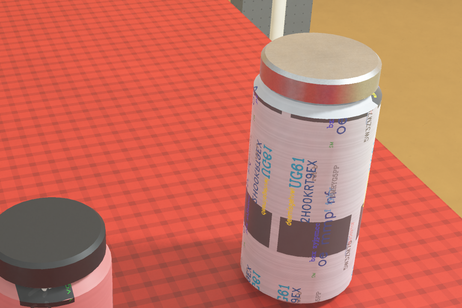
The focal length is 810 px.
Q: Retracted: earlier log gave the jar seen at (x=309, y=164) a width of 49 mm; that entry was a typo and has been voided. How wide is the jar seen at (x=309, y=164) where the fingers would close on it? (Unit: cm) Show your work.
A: Depth ≈ 45.3 cm
Edges: (248, 158), (367, 178)
Size in the image = sqrt((367 - 248)^2 + (178 - 158)^2) = 121 px
Physical size = depth * size in the image / focal length = 45.3 * 121 / 810 = 6.8 cm
